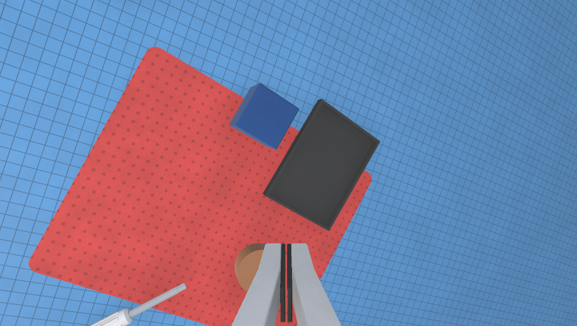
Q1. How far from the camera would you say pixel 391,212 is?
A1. 47.7cm

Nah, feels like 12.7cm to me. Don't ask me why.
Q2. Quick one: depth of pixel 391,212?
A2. 47.7cm

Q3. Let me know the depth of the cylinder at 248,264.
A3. 38.9cm

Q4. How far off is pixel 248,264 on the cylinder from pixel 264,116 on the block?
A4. 18.6cm

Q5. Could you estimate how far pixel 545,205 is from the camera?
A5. 58.6cm

